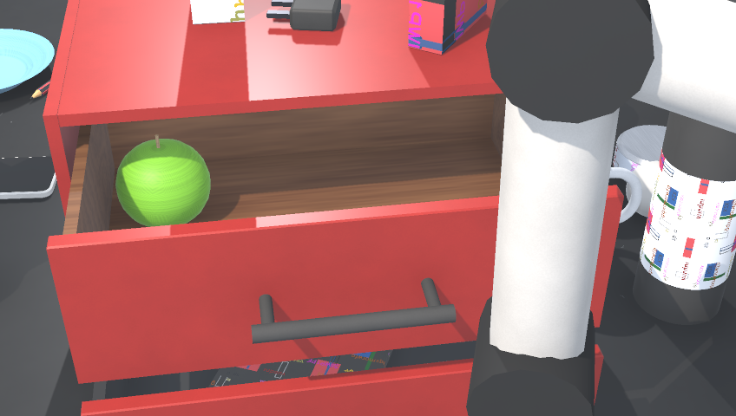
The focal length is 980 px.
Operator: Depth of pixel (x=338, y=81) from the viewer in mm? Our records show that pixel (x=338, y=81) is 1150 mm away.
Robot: 1150 mm, going by the figure you gave.
